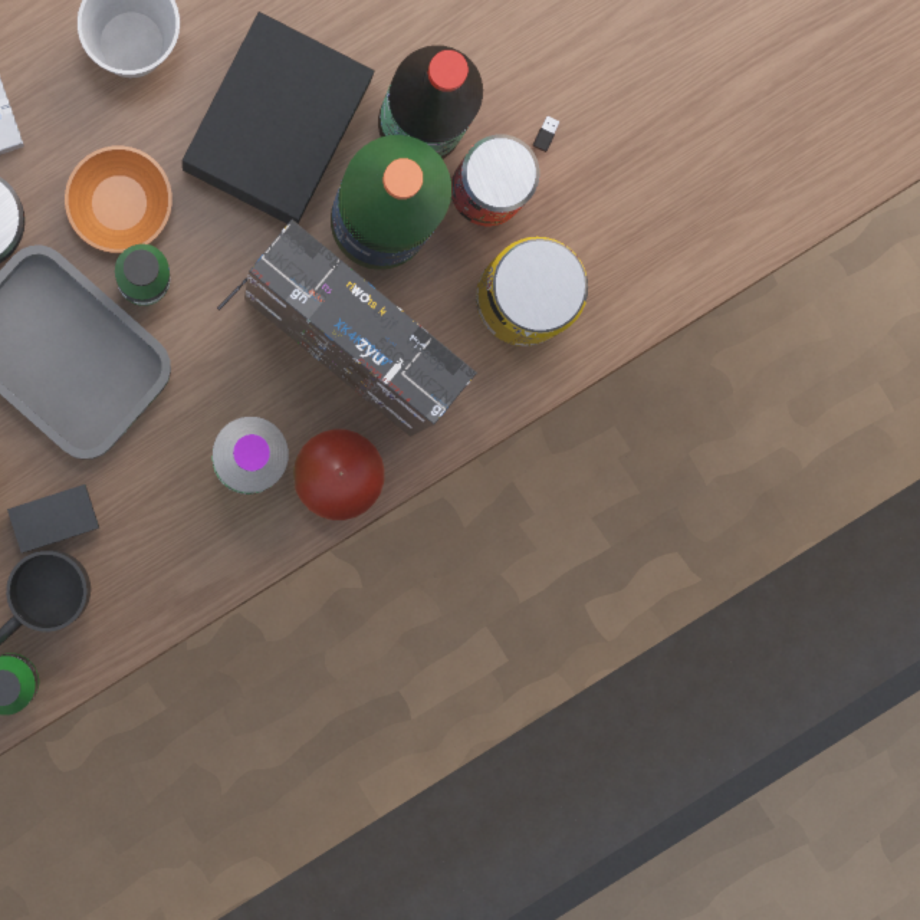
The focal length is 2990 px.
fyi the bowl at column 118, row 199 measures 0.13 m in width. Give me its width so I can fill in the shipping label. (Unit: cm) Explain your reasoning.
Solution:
True size ≈ 13.0 cm, as given
There's nothing to calculate: the width is 13.0 cm.
